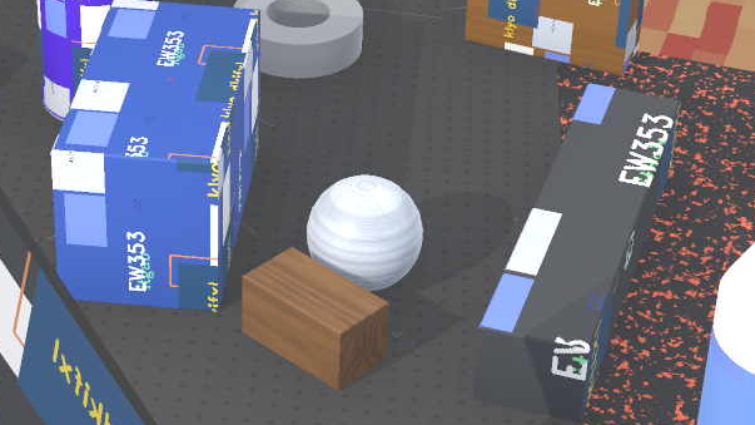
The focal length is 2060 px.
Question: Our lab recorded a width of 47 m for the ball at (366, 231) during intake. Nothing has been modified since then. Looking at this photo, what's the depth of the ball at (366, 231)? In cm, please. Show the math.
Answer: 47 m can't be right, so I'll go by the picture.
Actual size ≈ 4.7 cm
Endpoints: (318, 200), (418, 258)
Size in the image = √((418 − 318)² + (258 − 200)²) = 116 px
Distance = focal length × actual size / size in the image = 2060 × 4.7 / 116 = 83.5 cm
